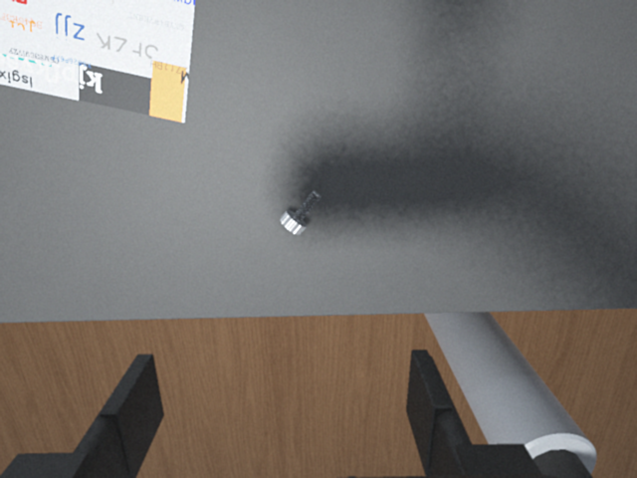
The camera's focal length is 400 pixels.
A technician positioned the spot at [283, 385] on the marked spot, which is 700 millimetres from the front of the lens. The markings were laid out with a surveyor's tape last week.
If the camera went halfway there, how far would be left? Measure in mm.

It works out to 350 millimetres.

